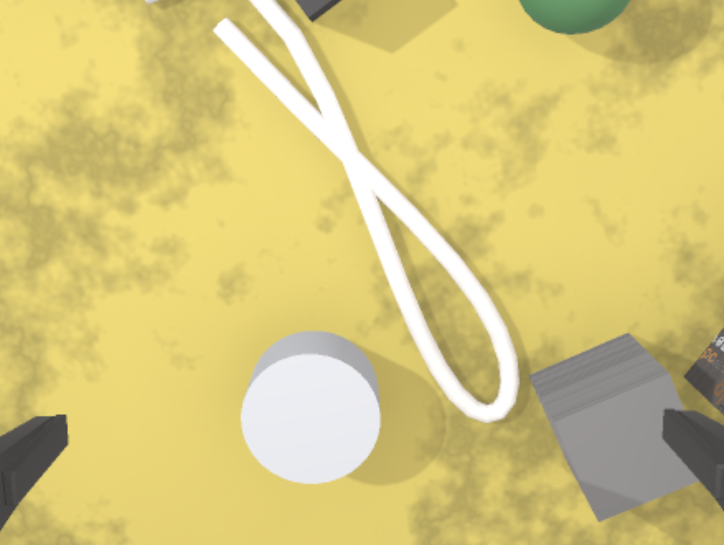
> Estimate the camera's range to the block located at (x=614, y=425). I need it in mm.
It's about 219 mm away.
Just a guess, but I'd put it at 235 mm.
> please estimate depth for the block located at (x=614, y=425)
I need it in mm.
Looks like 219 mm.
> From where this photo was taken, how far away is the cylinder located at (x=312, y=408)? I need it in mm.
Depth: 231 mm.
